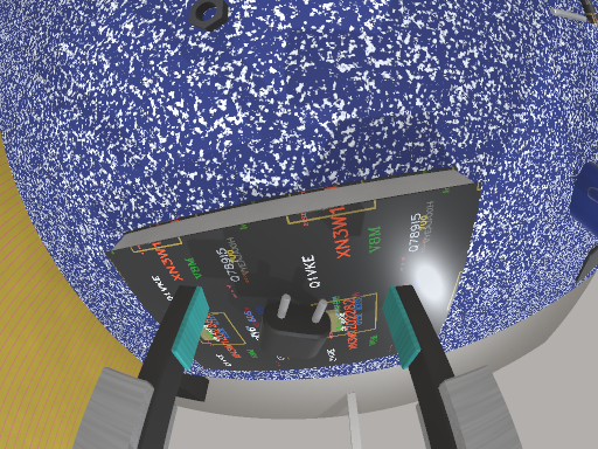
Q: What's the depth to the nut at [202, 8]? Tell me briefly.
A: Roughly 6.8 cm.
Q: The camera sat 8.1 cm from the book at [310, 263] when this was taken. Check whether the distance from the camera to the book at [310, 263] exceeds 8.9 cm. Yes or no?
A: no
